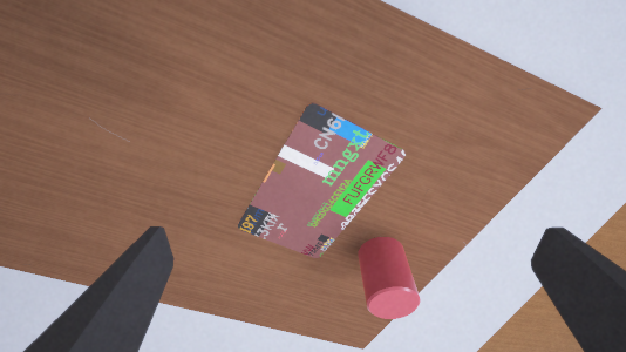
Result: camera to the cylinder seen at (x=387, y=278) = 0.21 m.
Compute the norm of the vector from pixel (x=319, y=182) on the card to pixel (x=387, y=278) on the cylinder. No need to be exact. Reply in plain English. It comes to 0.08 m.
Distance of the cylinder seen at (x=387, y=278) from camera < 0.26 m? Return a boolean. True
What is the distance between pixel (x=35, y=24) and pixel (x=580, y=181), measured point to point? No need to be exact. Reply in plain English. It comes to 0.33 m.
